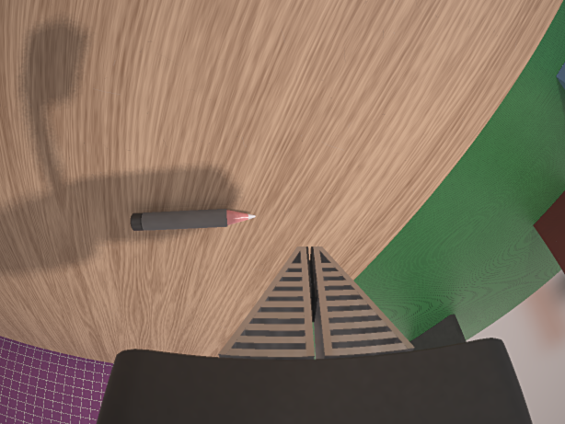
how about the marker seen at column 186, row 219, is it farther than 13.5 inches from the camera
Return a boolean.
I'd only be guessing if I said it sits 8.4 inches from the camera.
false

